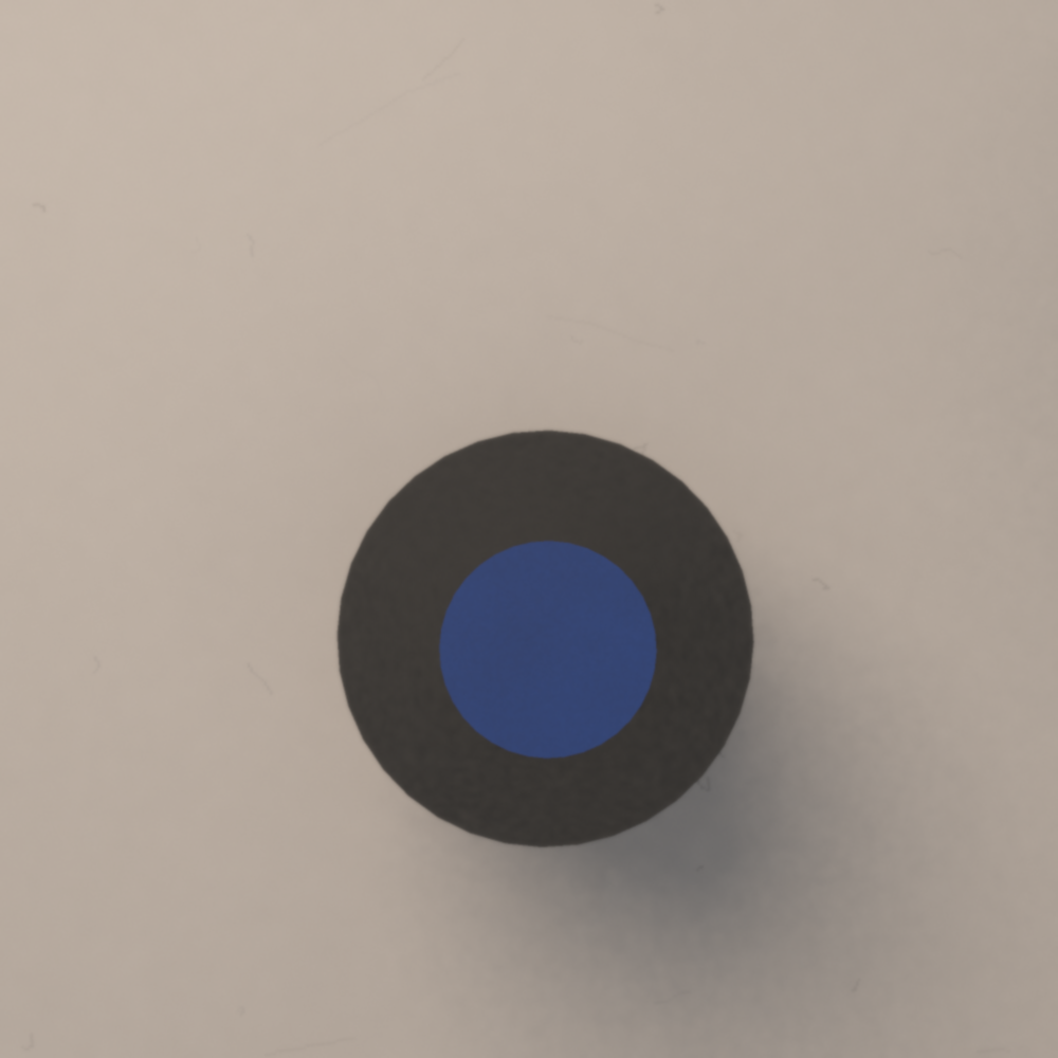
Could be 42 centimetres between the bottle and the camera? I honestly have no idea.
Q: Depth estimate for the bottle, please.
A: 33.8 centimetres.
